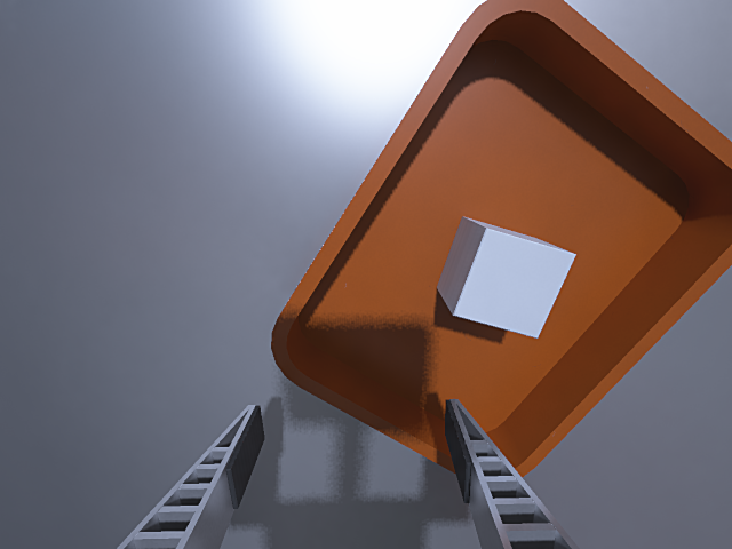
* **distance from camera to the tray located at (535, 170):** 5.9 inches
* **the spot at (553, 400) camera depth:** 6.4 inches
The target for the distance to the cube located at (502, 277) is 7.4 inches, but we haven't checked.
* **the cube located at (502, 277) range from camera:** 5 inches
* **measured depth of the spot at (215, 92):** 5.7 inches
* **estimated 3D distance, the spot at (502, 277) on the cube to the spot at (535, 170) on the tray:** 2.1 inches
